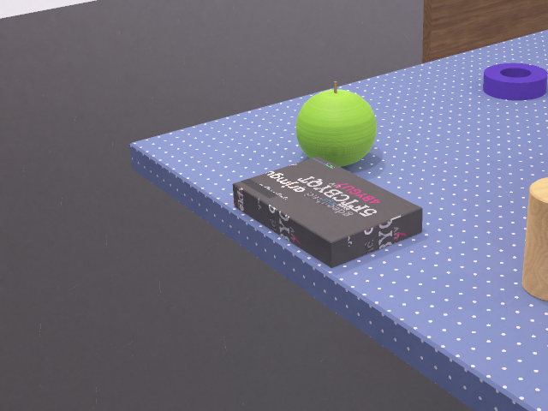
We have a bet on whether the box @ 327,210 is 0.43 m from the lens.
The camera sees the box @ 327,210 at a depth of 0.735 m.
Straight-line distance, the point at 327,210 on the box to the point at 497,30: 2.374 m.
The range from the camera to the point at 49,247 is 2.704 m.
